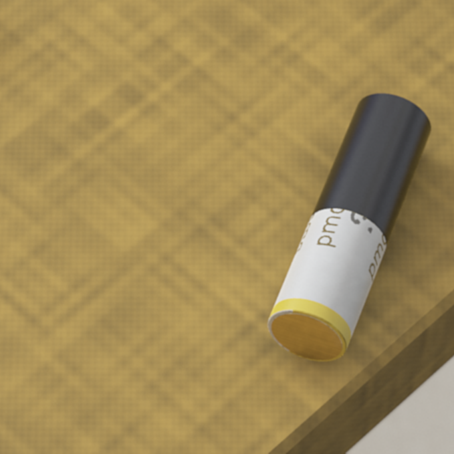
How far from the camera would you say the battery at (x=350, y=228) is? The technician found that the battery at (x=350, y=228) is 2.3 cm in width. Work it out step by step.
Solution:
Actual size ≈ 2.3 cm (your figure)
Edge pixels: (313, 212), (388, 241)
Size in pixels = √((388 - 313)² + (241 - 212)²) = 80 px
Focal length ≈ 2590 px
Depth = focal length · actual size / size in pixels = 2590 · 2.3 / 80 = 74.5 cm
